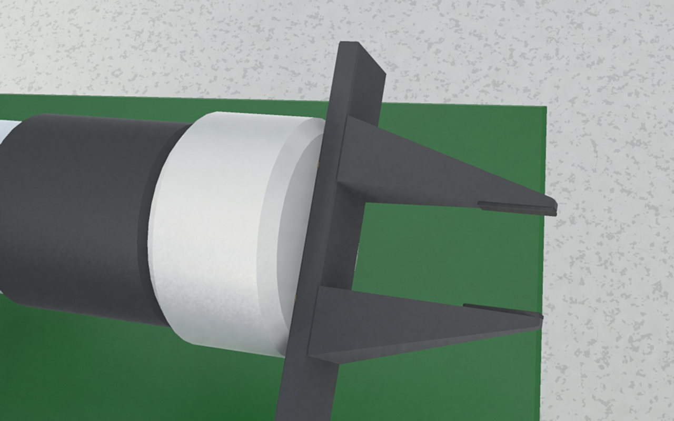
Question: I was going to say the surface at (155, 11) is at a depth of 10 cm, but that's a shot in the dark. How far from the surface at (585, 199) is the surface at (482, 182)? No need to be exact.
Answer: 113 cm

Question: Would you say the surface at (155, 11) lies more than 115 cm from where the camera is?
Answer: Yes

